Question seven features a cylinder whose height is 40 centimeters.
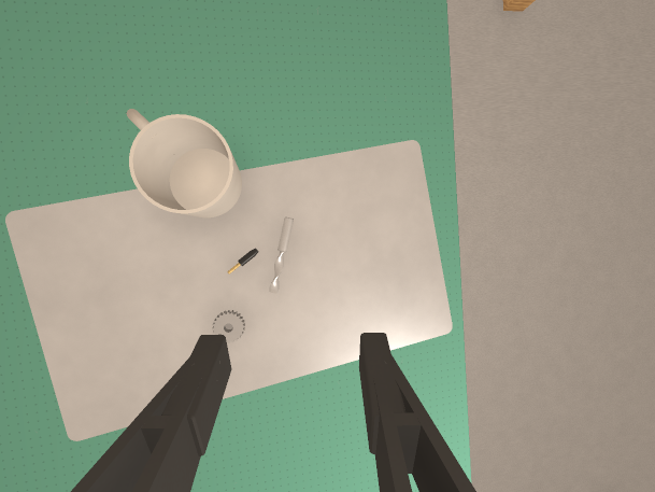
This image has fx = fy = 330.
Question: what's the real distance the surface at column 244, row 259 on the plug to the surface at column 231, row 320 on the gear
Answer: Somewhere around 7.3 centimeters.

